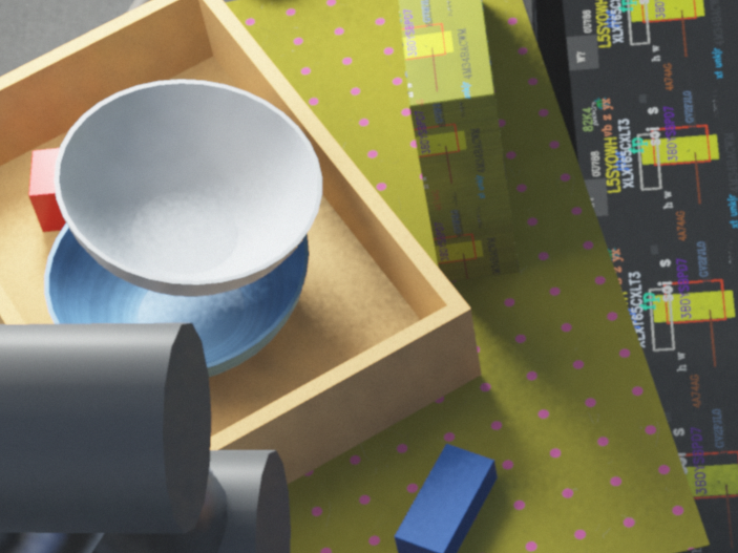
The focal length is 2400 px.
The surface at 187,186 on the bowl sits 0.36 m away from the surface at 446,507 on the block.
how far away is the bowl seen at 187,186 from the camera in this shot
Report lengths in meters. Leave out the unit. 1.95
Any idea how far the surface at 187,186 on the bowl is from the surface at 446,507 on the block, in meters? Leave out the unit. 0.36
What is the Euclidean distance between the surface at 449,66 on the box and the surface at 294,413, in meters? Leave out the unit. 0.28
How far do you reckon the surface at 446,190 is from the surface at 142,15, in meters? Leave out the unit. 0.36
